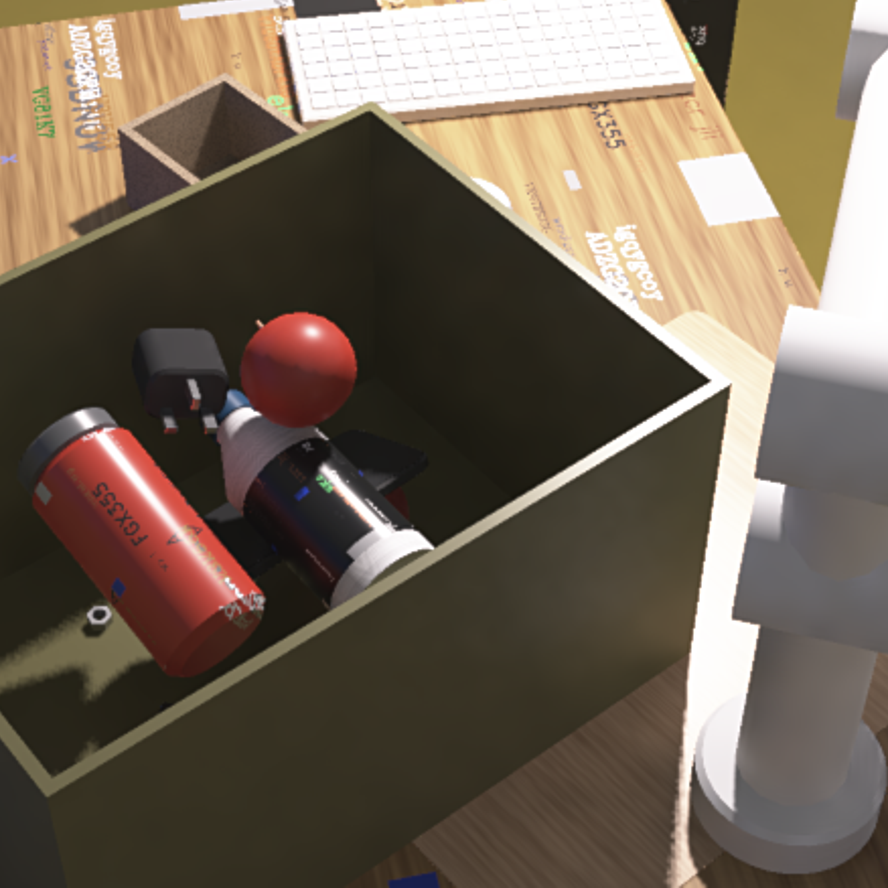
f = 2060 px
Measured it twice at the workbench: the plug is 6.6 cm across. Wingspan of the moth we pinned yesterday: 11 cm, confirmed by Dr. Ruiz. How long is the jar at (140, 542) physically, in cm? 20.4
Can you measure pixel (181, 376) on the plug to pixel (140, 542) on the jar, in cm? 14
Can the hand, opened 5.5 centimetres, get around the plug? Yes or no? No.
